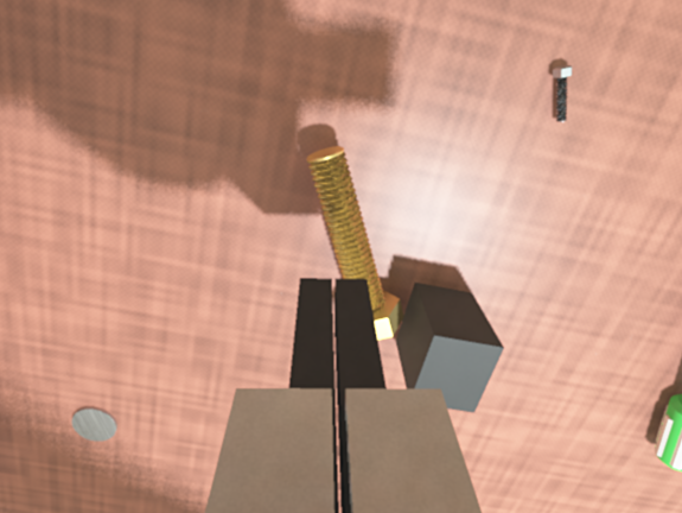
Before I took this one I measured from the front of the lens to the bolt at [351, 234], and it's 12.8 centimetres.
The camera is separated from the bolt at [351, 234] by 12.8 centimetres.
